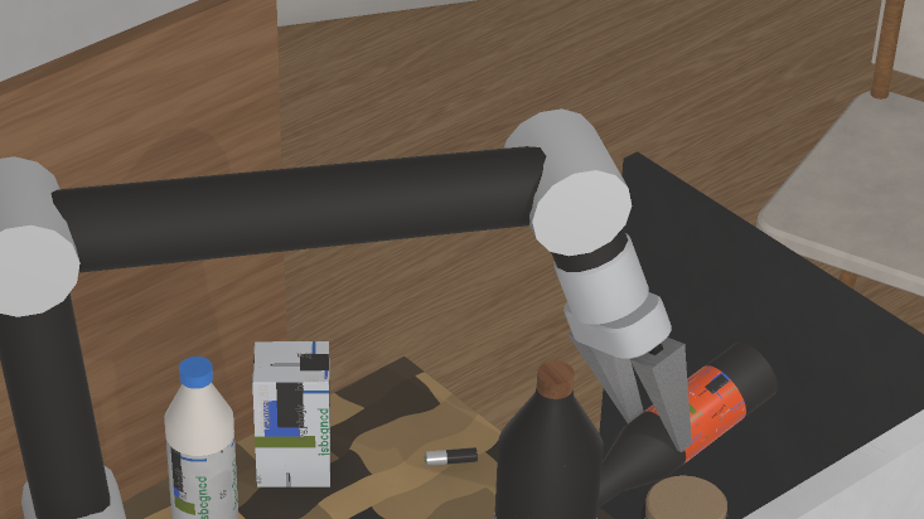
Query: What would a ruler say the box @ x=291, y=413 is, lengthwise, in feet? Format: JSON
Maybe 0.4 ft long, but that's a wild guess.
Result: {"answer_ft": 0.5}
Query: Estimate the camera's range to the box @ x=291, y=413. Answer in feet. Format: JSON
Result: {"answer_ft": 7.4}
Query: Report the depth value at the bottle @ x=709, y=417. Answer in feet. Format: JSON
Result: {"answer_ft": 7.1}
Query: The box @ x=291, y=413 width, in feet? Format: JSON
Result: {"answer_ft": 0.2}
